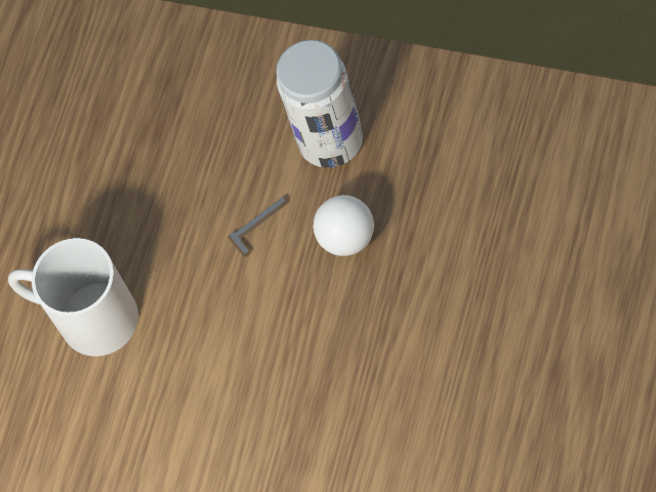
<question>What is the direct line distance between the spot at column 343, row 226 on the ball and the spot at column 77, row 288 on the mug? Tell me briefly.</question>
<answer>0.27 m</answer>
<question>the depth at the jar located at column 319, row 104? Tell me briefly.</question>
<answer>Estimated at 1.97 m.</answer>
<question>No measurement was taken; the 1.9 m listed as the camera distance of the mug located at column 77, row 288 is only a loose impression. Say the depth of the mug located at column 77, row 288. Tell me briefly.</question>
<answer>2.07 m from the camera.</answer>
